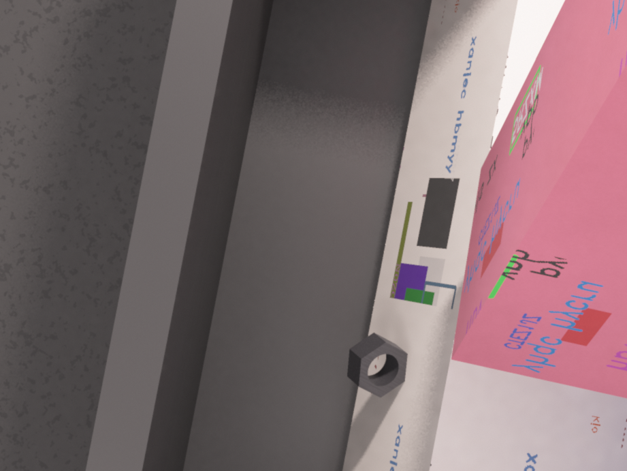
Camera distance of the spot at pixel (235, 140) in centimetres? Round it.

~56 centimetres

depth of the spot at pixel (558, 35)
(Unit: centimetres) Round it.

~41 centimetres

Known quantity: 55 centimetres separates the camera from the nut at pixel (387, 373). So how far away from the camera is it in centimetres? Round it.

55 centimetres

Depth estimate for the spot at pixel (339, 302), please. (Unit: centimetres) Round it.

~61 centimetres

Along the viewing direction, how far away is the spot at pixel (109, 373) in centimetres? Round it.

~44 centimetres

